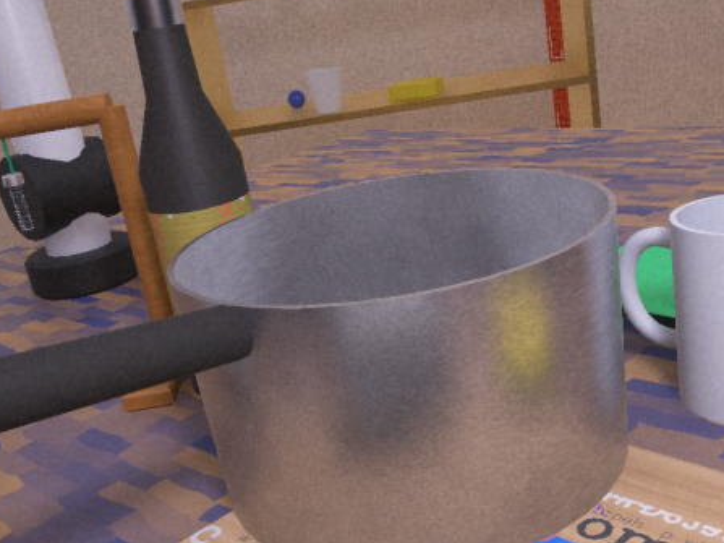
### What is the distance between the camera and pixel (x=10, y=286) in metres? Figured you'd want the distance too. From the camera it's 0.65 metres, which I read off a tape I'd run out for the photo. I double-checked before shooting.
0.65 meters, as you mentioned.

